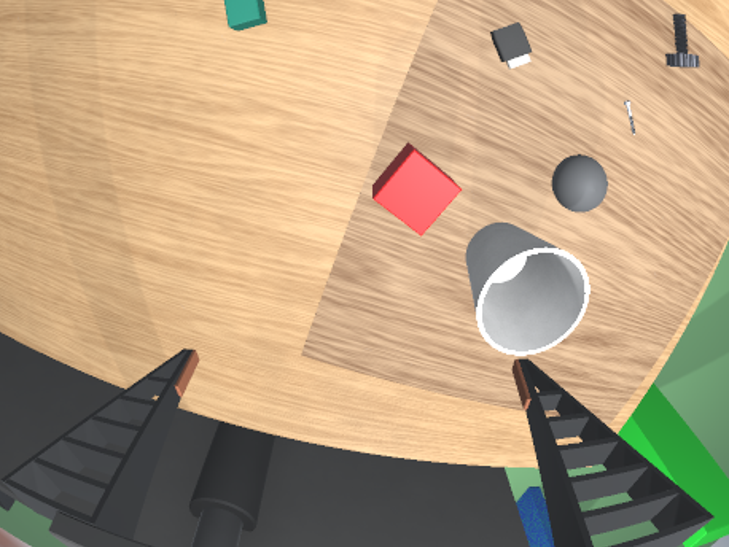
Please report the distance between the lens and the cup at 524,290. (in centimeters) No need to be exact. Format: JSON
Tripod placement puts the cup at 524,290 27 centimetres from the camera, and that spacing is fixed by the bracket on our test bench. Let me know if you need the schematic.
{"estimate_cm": 27}
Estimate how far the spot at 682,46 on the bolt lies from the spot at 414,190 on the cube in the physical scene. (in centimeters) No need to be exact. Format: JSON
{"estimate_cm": 23}
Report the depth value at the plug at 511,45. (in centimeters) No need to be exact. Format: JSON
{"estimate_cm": 21}
